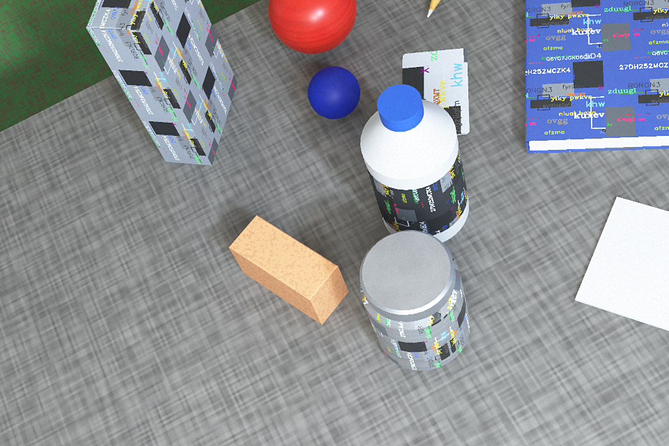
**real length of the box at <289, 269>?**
89 mm

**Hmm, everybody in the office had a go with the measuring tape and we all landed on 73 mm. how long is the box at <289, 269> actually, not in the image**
73 mm

